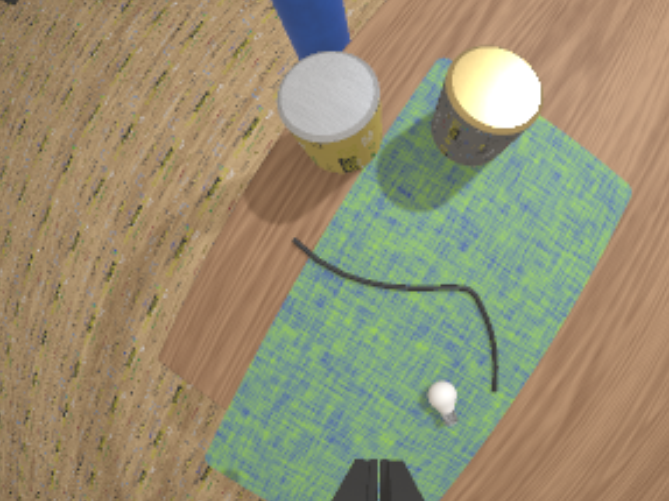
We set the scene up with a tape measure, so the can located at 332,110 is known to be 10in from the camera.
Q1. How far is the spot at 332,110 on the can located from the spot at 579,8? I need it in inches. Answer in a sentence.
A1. I get 13.1in.

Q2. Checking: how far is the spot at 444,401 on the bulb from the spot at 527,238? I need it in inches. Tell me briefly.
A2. 6.6in

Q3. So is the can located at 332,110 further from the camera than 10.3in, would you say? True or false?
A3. false

